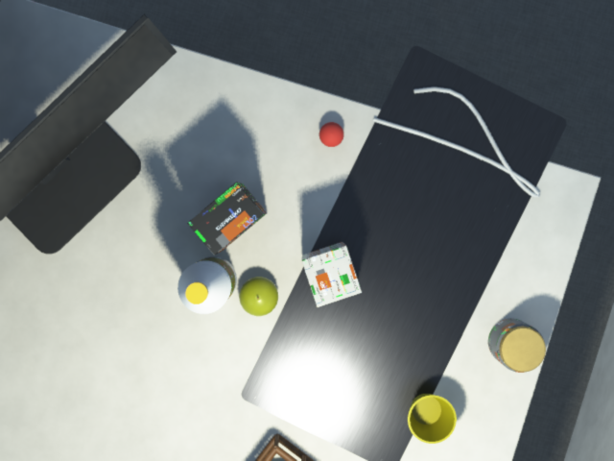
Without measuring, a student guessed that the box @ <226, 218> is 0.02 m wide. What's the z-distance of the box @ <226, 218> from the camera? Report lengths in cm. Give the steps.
Physical size ≈ 6.4 cm
Edges: (213, 201), (241, 235)
Size in the image = √((241 - 213)² + (235 - 201)²) = 44 px
Focal length ≈ 1220 px
Distance from the camera = focal length × physical size / size in the image = 1220 × 6.4 / 44 = 177.5 cm
